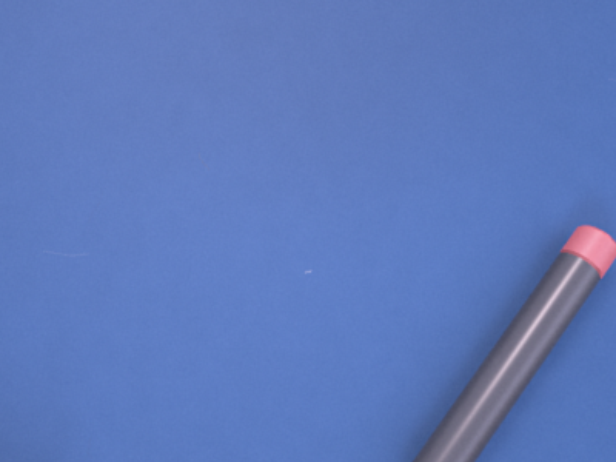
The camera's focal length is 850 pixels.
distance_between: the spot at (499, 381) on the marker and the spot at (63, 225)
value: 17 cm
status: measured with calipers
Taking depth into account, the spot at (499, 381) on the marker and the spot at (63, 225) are 17 cm apart.
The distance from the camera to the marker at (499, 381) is 29.5 cm.
